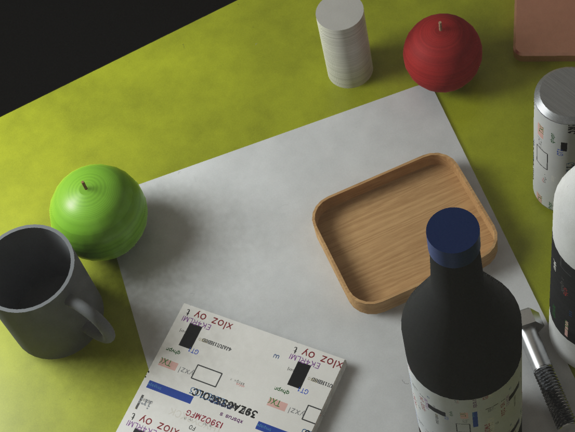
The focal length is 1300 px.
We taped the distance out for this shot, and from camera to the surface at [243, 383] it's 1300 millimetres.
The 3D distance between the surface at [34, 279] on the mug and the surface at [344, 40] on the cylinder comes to 423 millimetres.
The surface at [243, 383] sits 1300 millimetres from the camera.
